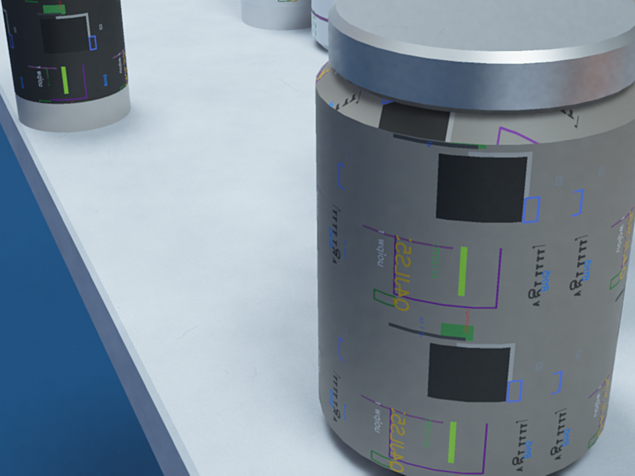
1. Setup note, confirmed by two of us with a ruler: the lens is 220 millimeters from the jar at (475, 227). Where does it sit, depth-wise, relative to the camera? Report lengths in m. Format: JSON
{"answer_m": 0.22}
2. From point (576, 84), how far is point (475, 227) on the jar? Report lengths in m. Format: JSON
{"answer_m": 0.035}
